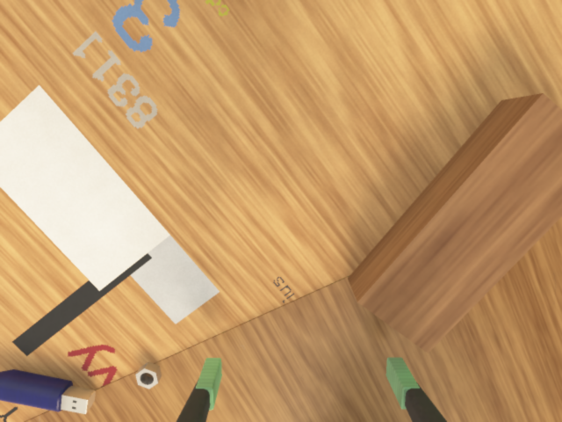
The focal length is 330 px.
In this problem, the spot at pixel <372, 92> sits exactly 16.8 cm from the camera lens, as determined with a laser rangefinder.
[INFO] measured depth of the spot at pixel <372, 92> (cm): 16.8
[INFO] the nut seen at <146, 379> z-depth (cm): 20.2
